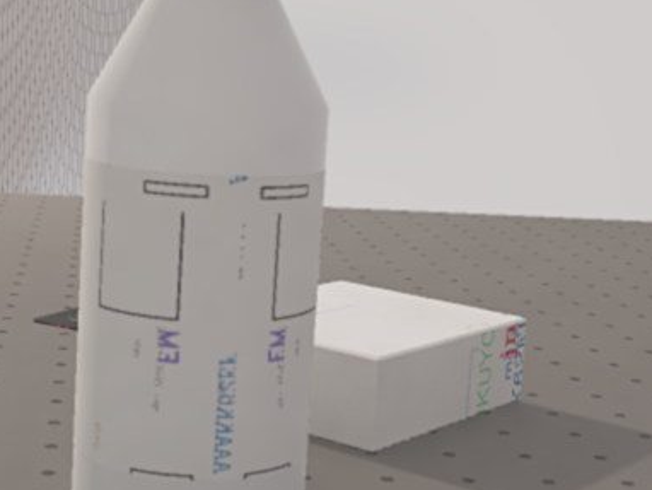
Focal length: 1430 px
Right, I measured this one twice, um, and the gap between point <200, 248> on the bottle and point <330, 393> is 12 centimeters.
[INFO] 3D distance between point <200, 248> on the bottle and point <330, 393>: 12 centimeters.
